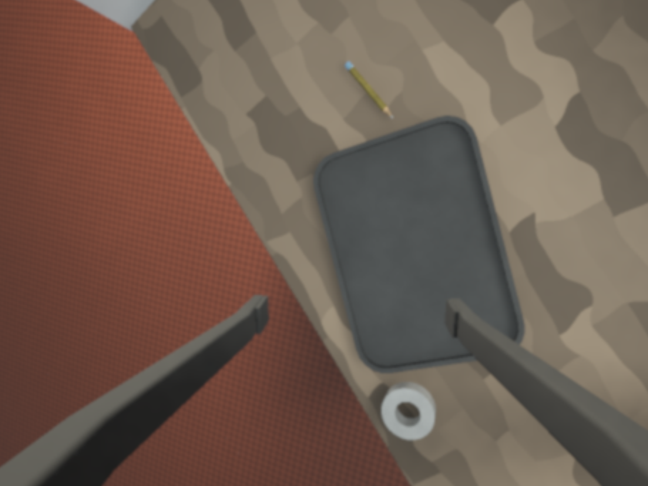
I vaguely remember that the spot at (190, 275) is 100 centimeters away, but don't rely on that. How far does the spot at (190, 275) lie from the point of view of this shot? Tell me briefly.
Approximately 140.2 centimeters.
